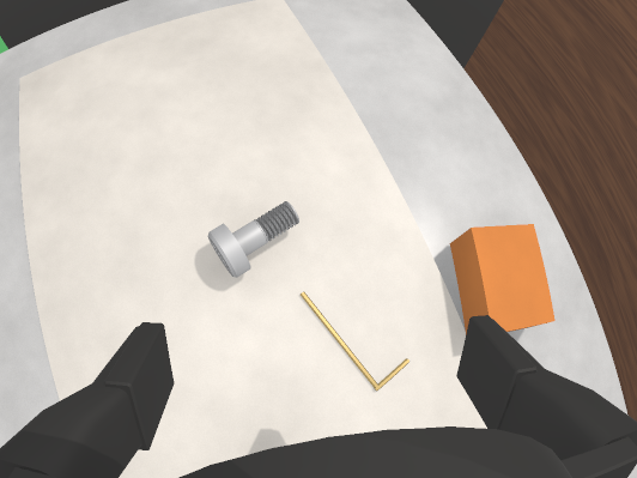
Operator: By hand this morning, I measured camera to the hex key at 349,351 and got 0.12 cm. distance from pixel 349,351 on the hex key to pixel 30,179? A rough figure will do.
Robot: approx. 25 cm
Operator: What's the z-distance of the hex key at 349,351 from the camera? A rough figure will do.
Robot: That 0.12 cm doesn't fit this picture. I'd estimate 22 cm.
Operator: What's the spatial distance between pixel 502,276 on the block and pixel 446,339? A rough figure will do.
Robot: approx. 5 cm
